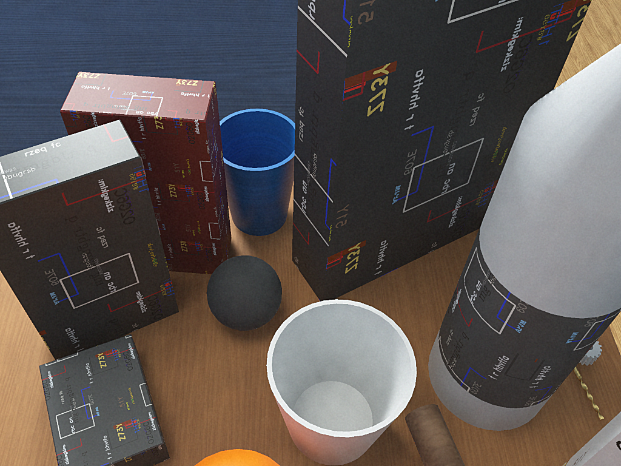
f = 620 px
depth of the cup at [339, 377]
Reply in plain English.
Around 451 mm.
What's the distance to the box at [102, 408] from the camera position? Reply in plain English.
Looks like 409 mm.
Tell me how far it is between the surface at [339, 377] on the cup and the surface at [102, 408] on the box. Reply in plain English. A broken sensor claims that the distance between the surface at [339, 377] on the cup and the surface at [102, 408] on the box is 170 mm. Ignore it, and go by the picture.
It comes to 164 mm.
